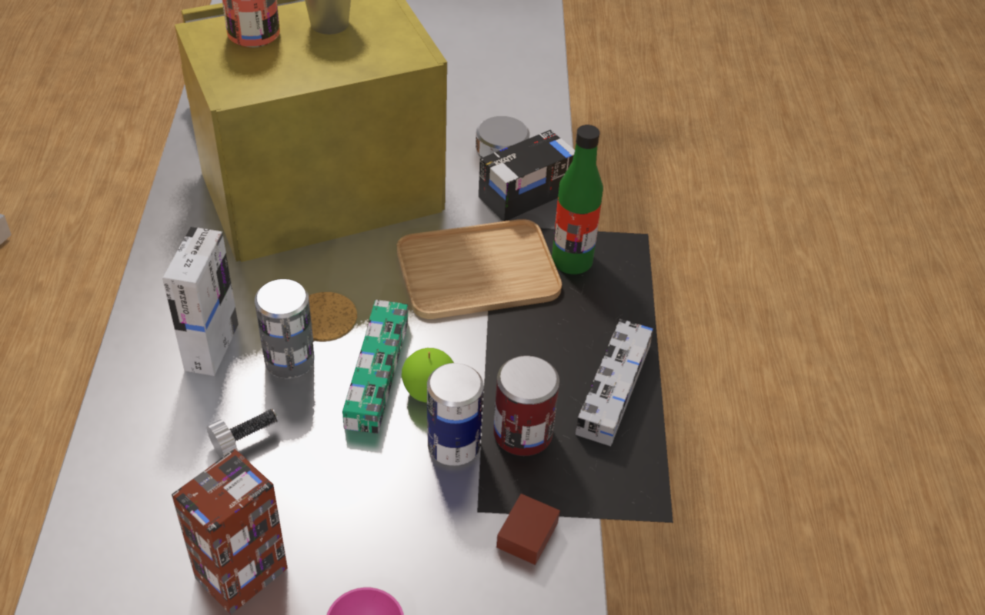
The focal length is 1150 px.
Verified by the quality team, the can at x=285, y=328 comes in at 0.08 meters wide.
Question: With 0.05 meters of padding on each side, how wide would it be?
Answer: 0.18 meters

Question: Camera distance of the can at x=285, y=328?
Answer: 1.79 meters

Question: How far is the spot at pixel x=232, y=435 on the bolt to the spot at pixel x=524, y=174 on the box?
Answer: 0.74 meters

